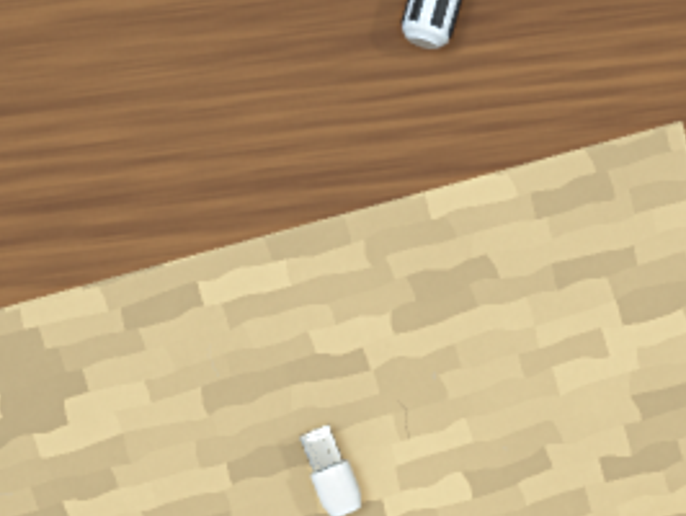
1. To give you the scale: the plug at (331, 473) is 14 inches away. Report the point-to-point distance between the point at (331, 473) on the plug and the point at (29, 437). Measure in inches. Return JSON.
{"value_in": 4}
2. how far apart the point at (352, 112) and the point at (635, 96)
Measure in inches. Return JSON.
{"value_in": 4}
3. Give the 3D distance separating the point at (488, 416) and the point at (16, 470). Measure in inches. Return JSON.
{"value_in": 6}
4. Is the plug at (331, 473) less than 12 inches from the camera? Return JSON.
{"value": false}
